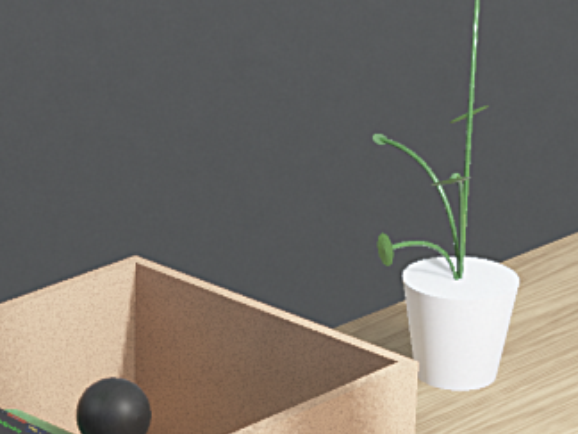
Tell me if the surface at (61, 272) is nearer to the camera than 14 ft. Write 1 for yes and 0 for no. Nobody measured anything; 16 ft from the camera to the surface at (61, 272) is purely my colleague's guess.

0

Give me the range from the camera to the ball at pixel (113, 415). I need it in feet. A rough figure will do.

7 ft

